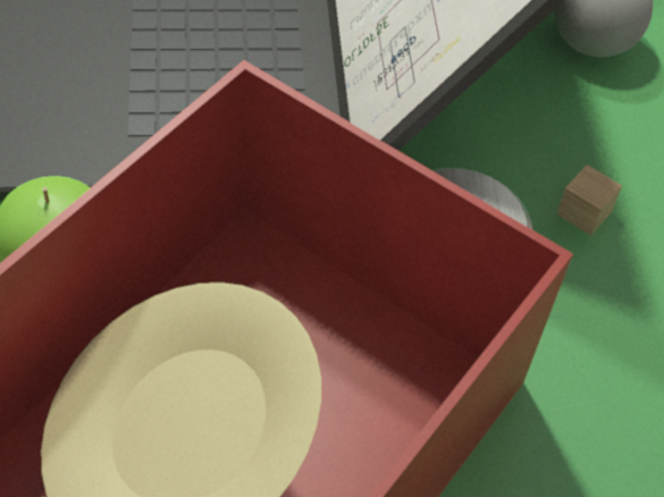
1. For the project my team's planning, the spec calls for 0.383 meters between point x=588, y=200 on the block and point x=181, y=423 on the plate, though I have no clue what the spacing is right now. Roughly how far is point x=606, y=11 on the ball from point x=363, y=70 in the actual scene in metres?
Roughly 0.167 meters.
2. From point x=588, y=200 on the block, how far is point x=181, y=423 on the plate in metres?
Around 0.289 meters.
